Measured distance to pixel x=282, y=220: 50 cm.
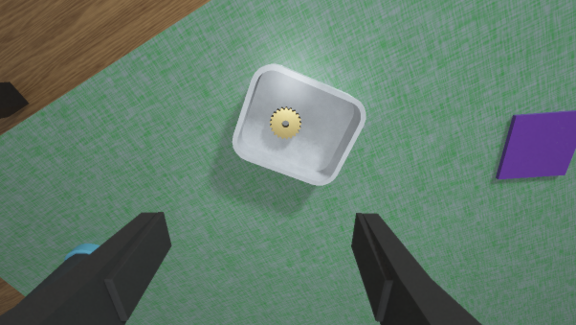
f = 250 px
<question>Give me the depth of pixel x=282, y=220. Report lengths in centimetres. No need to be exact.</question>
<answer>50 cm</answer>
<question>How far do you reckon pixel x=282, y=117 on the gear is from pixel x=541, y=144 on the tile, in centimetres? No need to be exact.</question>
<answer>44 cm</answer>
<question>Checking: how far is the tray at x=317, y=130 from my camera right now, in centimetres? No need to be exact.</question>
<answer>42 cm</answer>
